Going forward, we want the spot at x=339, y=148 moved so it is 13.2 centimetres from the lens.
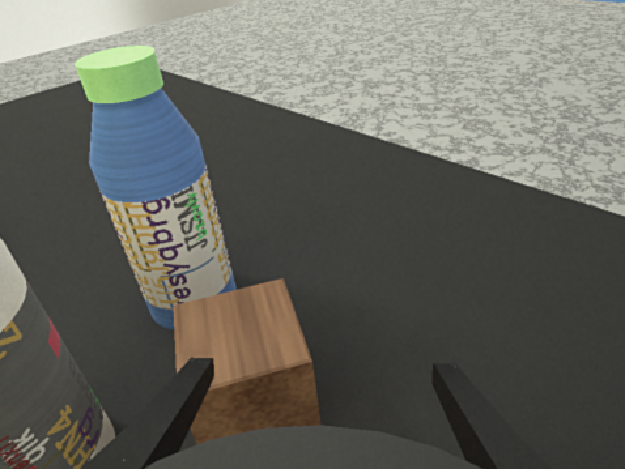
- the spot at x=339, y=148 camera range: 39.3 centimetres.
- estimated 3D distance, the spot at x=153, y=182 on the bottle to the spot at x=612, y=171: 187.8 centimetres.
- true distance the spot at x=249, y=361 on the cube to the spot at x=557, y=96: 253.1 centimetres.
